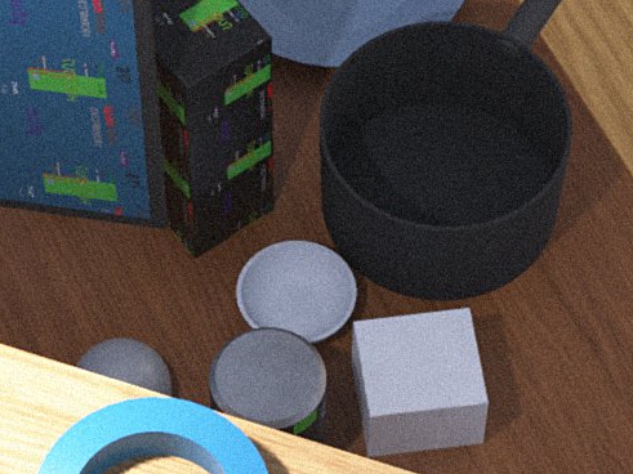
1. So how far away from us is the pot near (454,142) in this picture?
Approximately 1.96 metres.
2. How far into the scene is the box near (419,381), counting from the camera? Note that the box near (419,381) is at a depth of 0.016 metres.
That 0.016 metres doesn't fit this picture. I'd estimate 1.79 metres.
